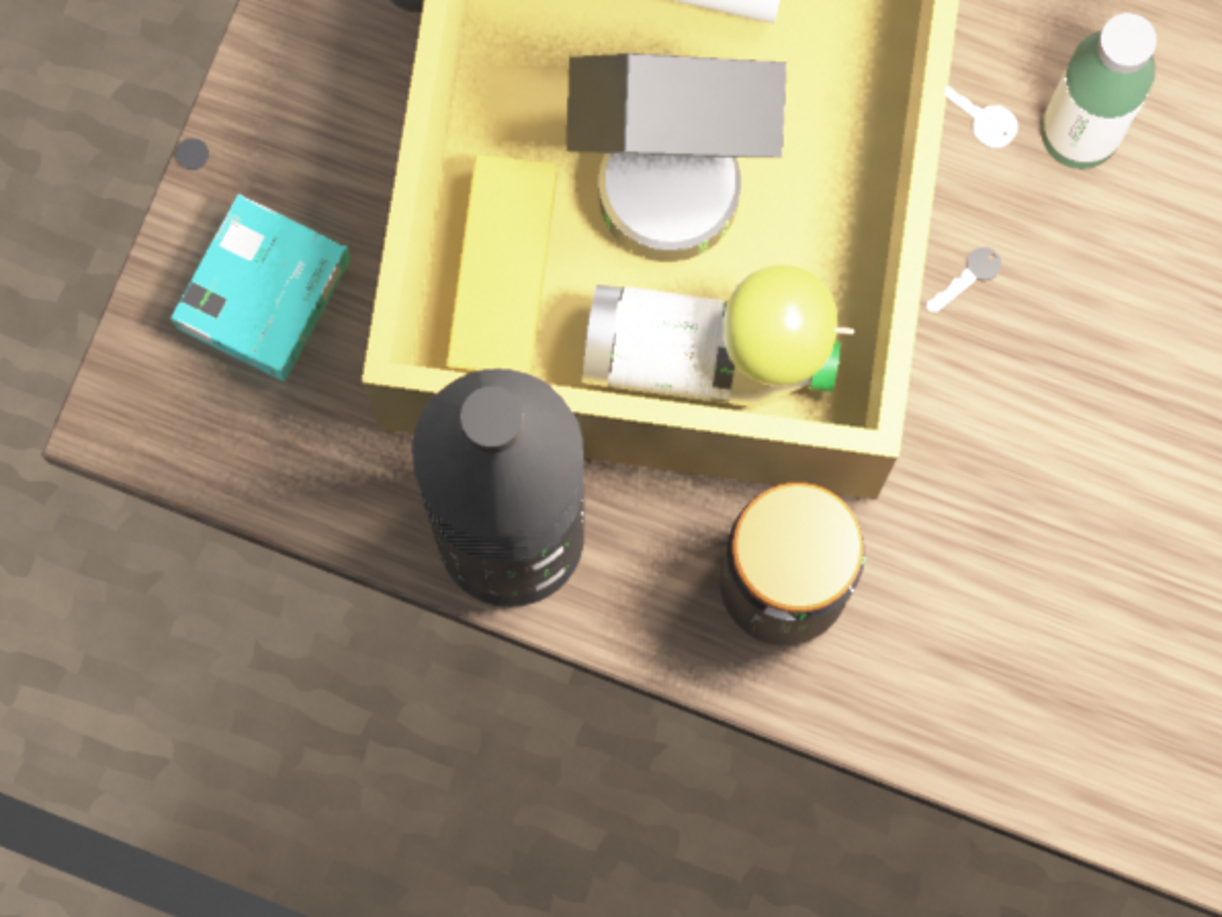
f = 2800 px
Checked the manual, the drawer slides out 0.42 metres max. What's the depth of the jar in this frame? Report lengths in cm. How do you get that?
Real size: about 7.3 cm
Endpoints: (728, 543), (854, 585)
Size in the image = sqrt((854 - 728)^2 + (585 - 543)^2) = 133 px
Distance = focal length * real size / size in the image = 2800 * 7.3 / 133 = 153.7 cm
